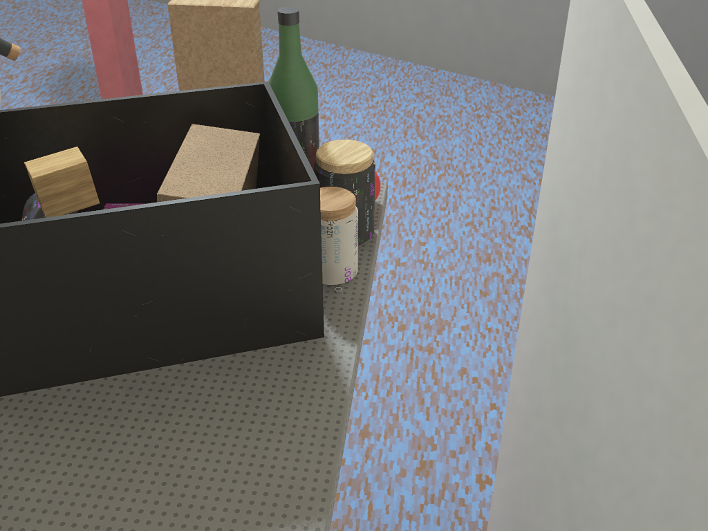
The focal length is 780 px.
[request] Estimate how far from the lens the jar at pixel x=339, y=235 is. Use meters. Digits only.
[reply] 1.018
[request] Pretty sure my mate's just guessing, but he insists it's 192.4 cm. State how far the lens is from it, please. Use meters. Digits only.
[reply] 1.018
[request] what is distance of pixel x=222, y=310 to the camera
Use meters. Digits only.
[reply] 0.914
